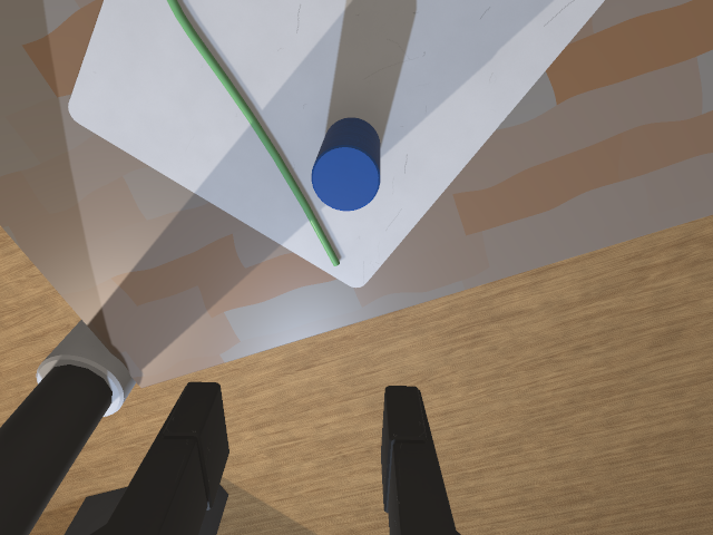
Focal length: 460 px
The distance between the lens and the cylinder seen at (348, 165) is 29 cm.
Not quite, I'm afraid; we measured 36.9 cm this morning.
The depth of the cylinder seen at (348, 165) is 36.9 cm.
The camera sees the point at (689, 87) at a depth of 41.9 cm.
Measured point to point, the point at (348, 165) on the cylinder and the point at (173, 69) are 20.2 cm apart.
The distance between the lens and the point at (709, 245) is 159.9 cm.
